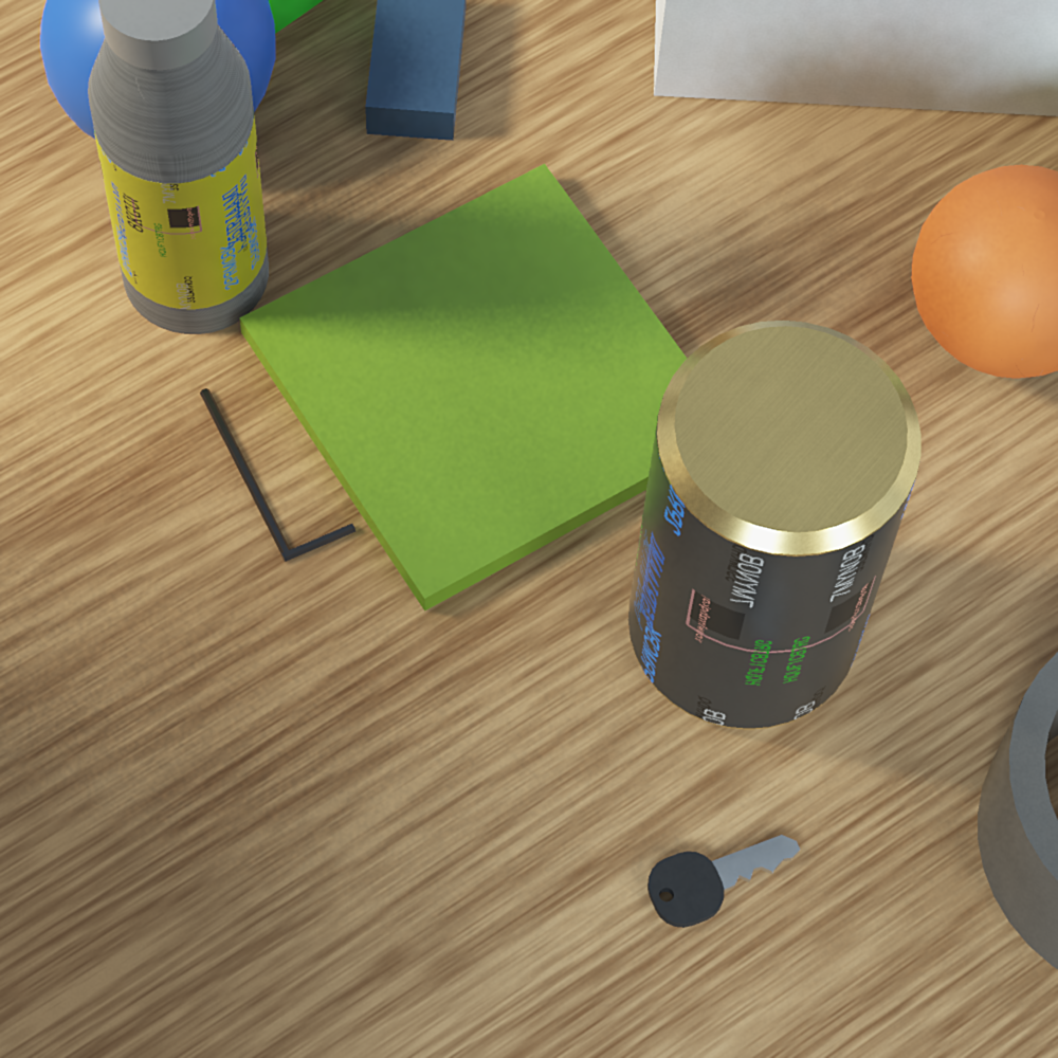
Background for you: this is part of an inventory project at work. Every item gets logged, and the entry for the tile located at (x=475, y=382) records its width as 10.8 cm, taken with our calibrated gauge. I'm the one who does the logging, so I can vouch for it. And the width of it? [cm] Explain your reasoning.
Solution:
Actual size = 10.8 cm (given)
Answer: 10.8 cm
